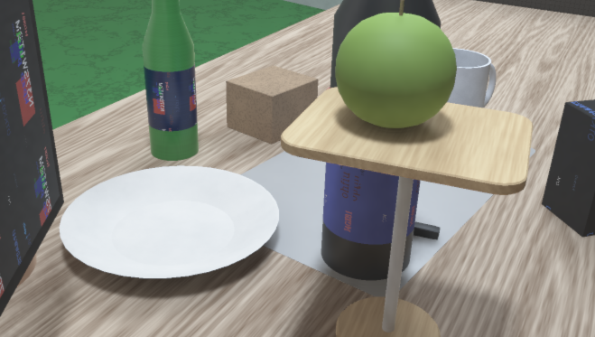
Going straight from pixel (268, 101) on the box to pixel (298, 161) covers 8.8 centimeters.
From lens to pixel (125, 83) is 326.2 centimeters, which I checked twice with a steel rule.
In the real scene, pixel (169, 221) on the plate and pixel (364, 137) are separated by 30.9 centimeters, point to point.
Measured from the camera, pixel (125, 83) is 326.2 centimeters away.
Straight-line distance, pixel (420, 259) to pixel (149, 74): 37.9 centimeters.
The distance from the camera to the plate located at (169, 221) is 66.7 centimeters.
